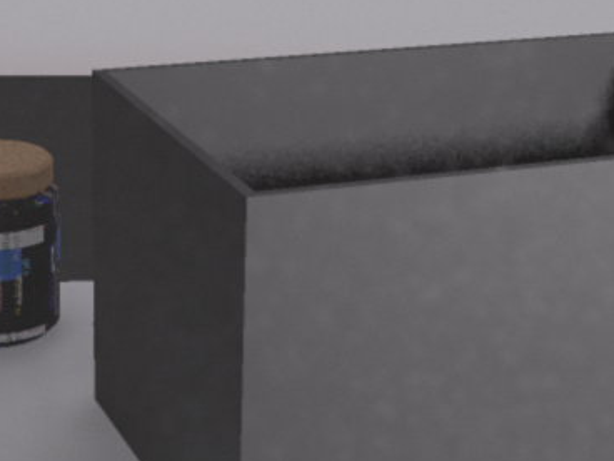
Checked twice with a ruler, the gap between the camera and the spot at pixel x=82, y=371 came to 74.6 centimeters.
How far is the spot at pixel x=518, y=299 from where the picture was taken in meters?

0.585

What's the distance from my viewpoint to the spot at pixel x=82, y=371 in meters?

0.746

